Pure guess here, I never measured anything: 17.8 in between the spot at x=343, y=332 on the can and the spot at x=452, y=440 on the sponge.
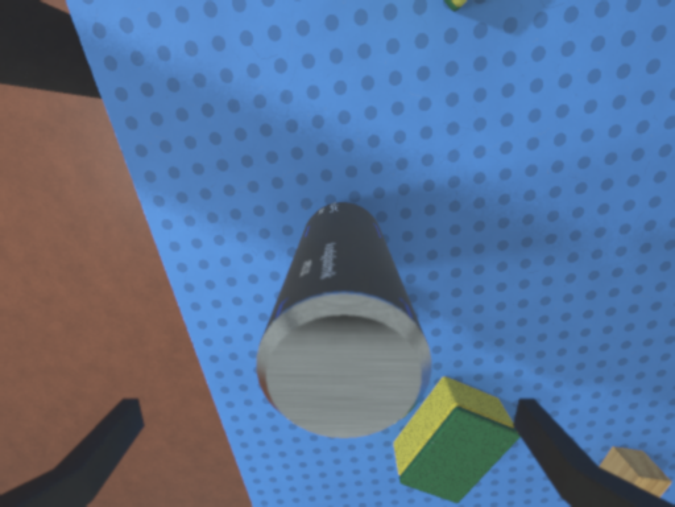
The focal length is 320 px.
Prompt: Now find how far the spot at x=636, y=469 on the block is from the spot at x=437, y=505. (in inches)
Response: About 6.8 in

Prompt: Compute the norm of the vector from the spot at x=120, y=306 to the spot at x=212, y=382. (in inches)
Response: About 35.2 in

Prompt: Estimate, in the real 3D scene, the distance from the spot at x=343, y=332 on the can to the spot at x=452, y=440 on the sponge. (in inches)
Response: About 8 in

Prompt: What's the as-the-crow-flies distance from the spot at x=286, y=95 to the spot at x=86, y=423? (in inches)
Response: About 57.5 in

